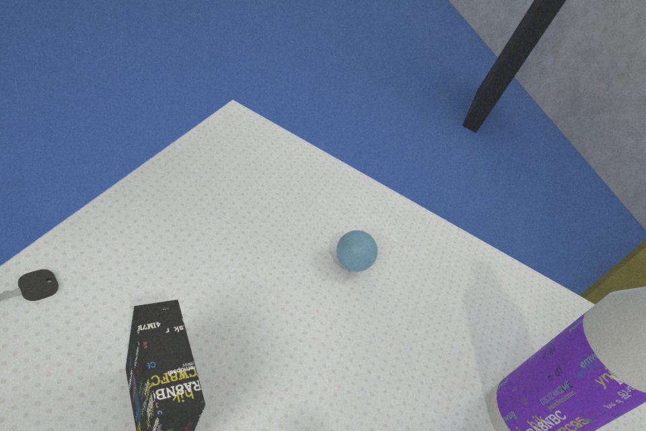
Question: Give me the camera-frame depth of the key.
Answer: 14.3 inches

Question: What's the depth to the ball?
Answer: 18 inches

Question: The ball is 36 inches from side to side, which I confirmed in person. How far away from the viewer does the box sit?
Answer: 10.8 inches

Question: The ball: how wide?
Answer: 36 inches can't be right. It looks like about 1.5 inches.

